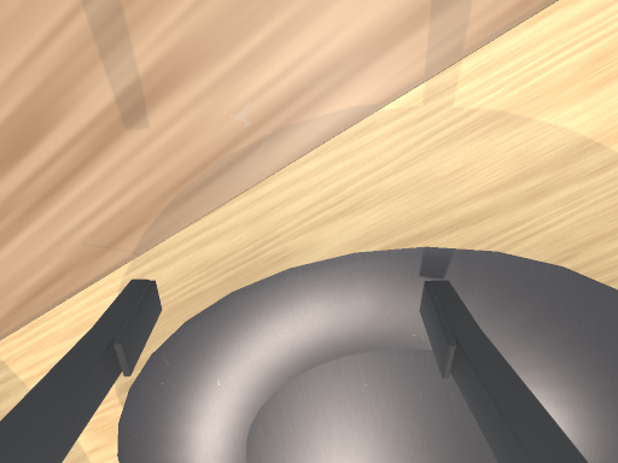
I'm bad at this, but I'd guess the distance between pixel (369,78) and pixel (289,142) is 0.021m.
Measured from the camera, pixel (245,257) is 0.119m away.
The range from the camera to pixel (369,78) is 0.097m.
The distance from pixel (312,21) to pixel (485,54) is 0.039m.
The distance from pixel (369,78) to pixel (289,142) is 0.024m.
